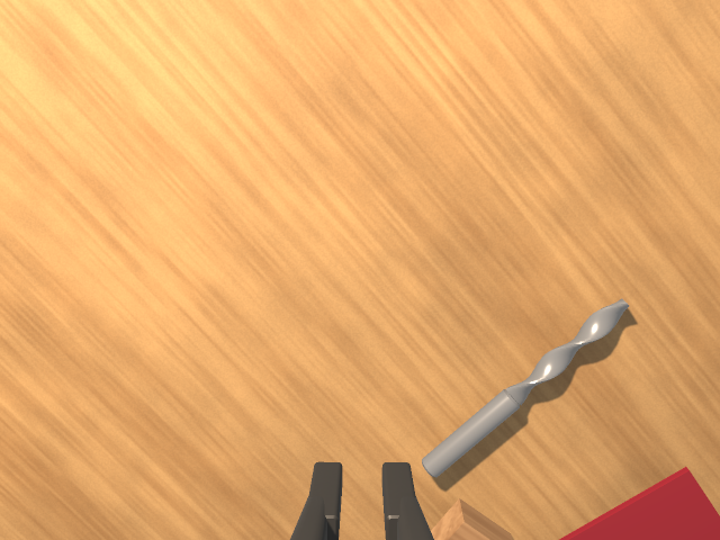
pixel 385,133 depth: 9.6 inches.
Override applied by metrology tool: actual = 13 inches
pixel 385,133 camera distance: 13 inches.
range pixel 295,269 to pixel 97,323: 4.4 inches.
